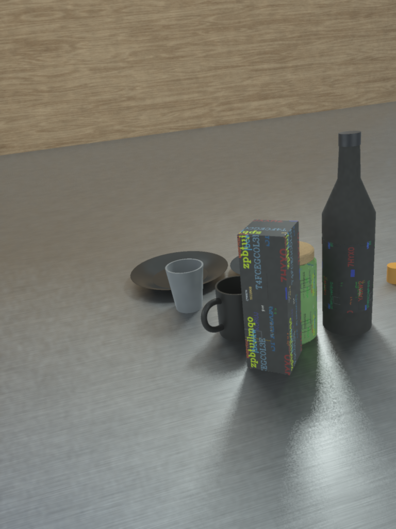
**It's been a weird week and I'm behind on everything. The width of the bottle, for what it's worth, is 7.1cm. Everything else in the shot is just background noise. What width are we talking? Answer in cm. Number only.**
7.1

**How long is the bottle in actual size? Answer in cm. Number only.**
29.2

